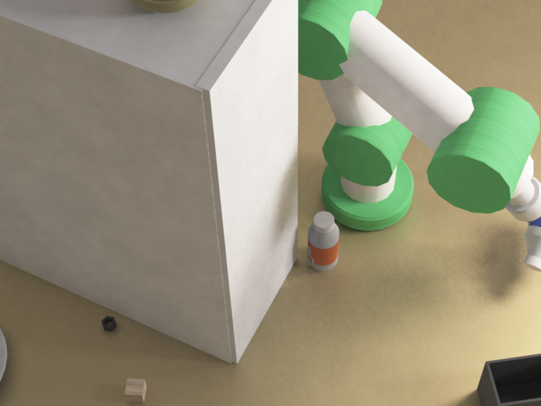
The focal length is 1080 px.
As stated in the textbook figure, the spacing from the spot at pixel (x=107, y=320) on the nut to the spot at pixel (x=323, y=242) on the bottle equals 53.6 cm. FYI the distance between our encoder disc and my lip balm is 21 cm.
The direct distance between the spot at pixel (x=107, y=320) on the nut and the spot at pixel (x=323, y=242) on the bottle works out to 53.6 cm.
